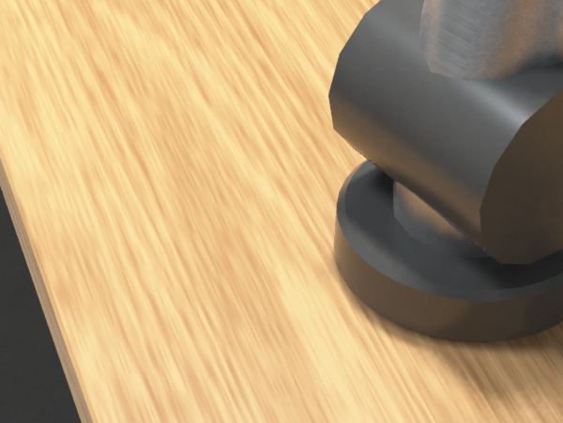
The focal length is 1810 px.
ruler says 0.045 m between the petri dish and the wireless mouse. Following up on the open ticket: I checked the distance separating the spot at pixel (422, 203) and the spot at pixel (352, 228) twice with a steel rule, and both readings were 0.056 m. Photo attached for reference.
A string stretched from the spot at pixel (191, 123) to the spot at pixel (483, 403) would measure 0.363 m.
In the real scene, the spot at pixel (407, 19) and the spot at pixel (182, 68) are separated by 0.325 m, point to point.
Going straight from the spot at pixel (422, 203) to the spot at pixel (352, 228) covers 0.056 m.
